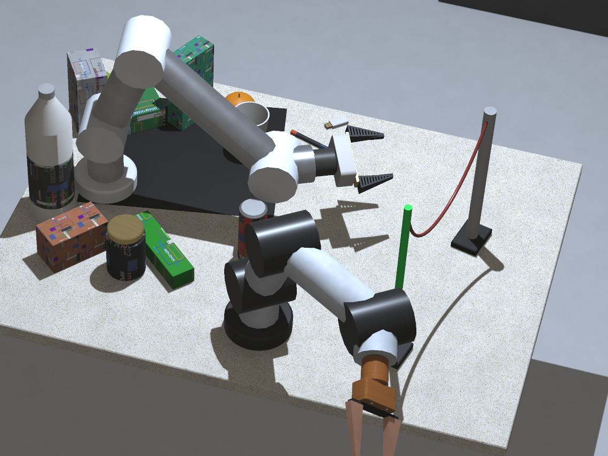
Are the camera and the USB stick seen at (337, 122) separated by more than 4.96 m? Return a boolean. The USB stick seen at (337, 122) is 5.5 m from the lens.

true

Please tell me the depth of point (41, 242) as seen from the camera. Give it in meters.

5.07 m

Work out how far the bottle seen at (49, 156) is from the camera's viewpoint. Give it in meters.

5.04 m

